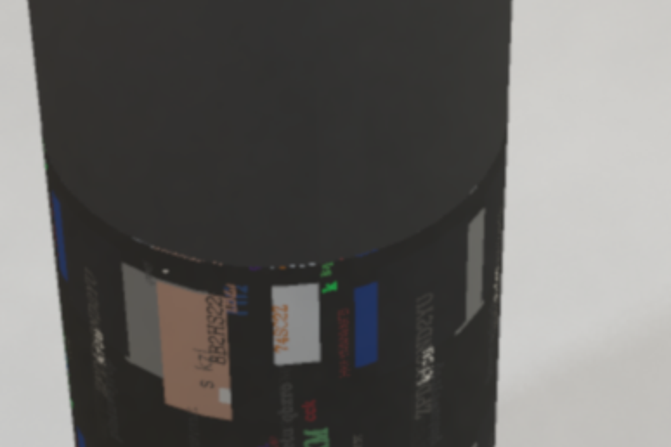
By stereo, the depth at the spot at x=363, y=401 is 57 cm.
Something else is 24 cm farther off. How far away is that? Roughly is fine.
81 cm

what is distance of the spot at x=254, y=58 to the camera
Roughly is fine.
approx. 51 cm

